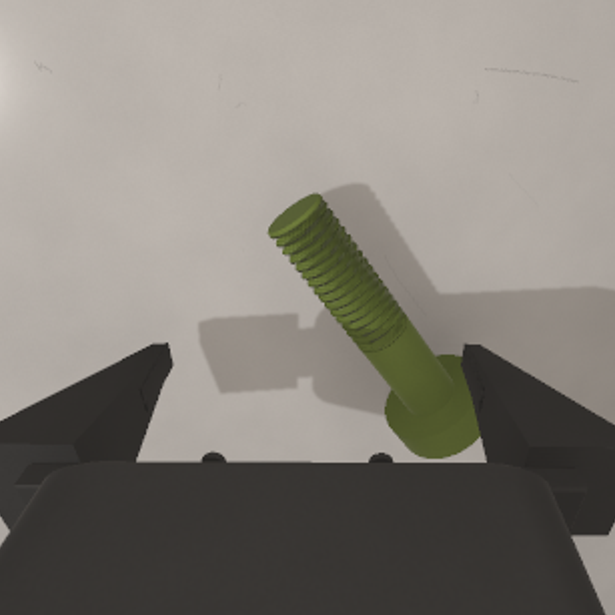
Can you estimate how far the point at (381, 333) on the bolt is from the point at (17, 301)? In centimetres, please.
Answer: 12.2 centimetres.
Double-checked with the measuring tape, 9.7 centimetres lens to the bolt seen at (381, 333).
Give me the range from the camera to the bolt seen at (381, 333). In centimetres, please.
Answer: 9.7 centimetres.
